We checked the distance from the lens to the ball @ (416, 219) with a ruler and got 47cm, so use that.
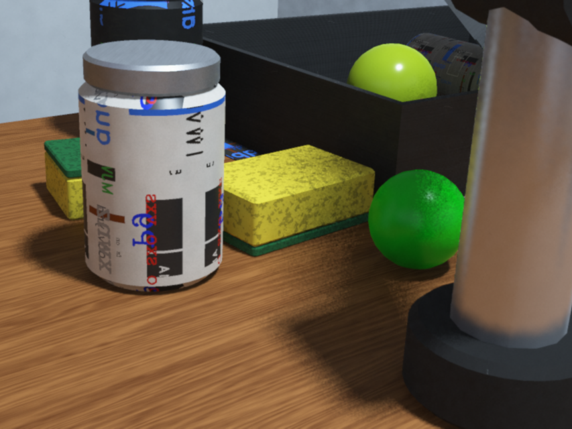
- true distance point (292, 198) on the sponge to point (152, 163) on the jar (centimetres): 10.9
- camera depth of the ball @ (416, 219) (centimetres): 47
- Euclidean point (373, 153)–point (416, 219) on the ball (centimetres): 11.8
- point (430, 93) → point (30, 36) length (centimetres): 157.9
